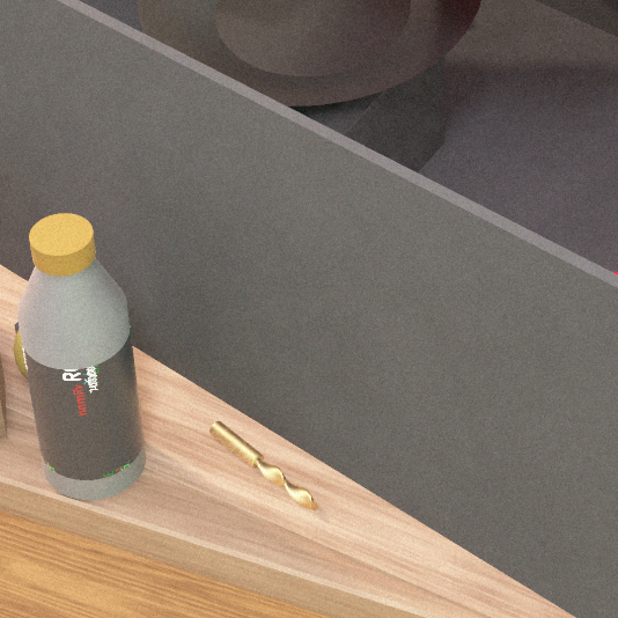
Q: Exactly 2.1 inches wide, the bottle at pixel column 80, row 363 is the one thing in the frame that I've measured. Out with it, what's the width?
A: 2.1 inches.
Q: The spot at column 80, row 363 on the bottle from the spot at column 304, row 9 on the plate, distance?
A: 12.1 inches.
